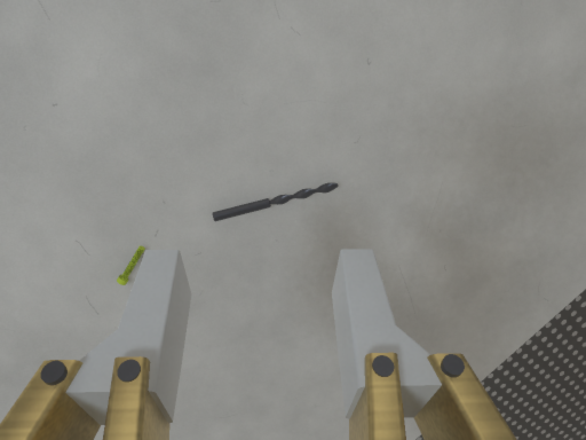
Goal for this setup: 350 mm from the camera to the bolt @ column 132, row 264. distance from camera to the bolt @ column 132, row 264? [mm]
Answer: 253
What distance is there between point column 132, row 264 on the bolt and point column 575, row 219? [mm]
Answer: 319
